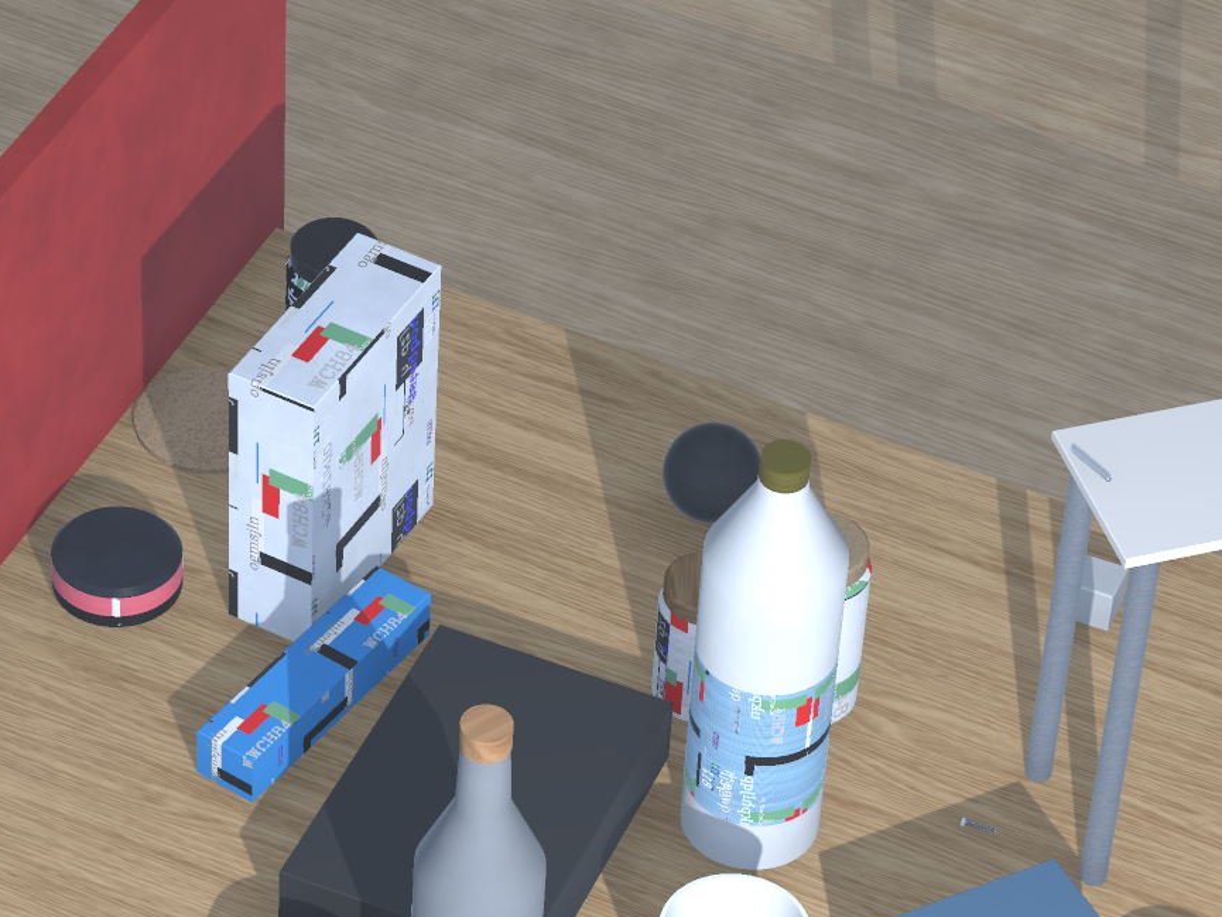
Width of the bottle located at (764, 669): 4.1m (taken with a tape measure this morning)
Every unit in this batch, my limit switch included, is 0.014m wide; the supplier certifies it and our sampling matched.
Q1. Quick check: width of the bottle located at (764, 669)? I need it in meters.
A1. I think there's been a mix-up: it looks like 0.09m, not 4.1m.

